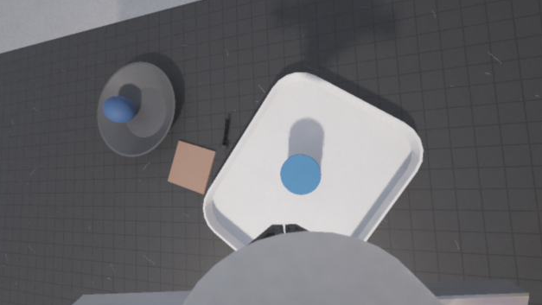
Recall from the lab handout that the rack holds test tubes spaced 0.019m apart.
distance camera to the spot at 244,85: 0.278m
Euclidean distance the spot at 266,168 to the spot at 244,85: 0.123m
